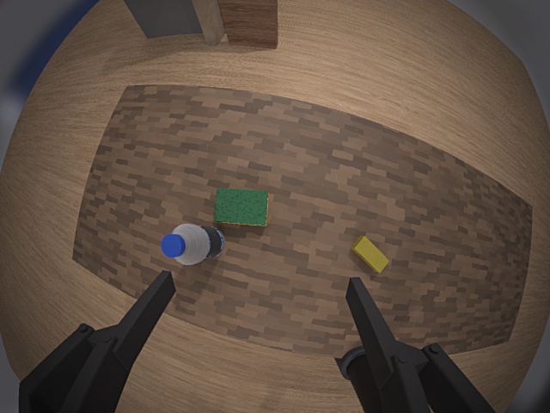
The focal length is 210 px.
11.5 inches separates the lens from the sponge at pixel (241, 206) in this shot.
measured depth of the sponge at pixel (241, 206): 11.5 inches
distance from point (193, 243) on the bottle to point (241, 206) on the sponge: 3.9 inches
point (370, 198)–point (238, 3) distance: 43.8 inches
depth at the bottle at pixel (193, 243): 8.2 inches
